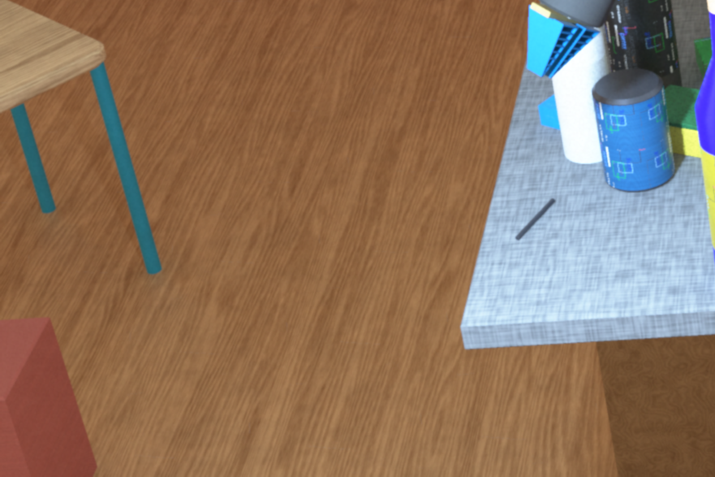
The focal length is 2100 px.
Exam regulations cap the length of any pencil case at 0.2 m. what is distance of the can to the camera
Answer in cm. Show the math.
True size ≈ 12.7 cm
Edge pixels: (624, 69), (642, 191)
Apparent size = √((642 - 624)² + (191 - 69)²) = 123 px
Depth = focal length · true size / apparent size = 2100 · 12.7 / 123 = 216.8 cm
